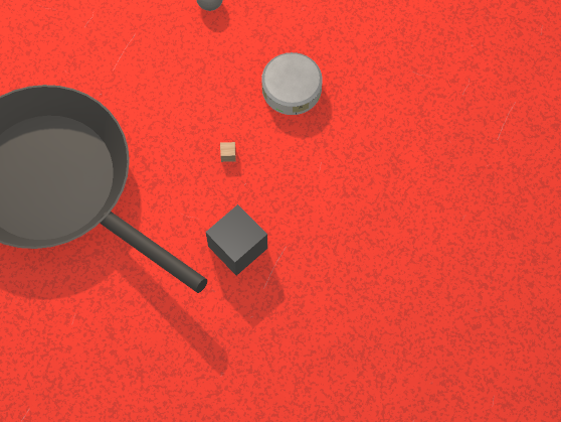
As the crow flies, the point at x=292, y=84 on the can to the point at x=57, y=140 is 0.3m.
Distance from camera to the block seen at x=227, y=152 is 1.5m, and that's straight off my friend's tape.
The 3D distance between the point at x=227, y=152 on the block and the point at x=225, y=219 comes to 0.1m.
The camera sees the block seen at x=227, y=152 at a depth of 1.5m.
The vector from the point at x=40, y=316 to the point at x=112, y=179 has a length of 0.2m.
